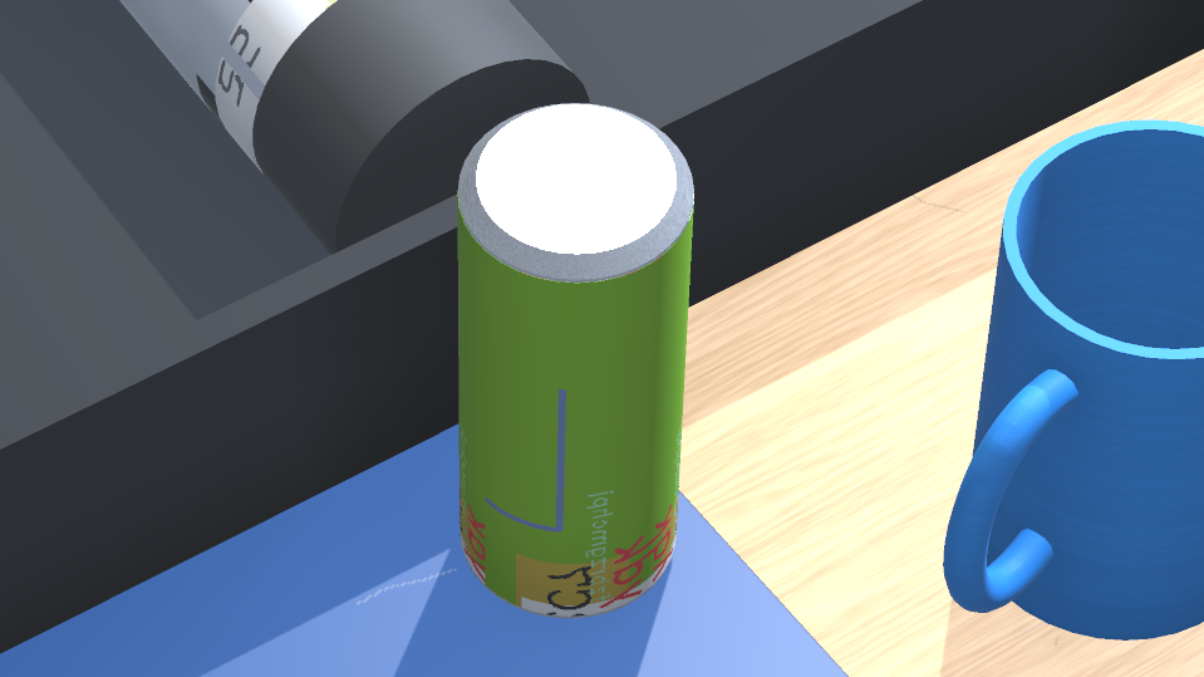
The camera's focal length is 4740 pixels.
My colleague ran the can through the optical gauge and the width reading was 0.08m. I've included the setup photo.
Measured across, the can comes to 0.08m.
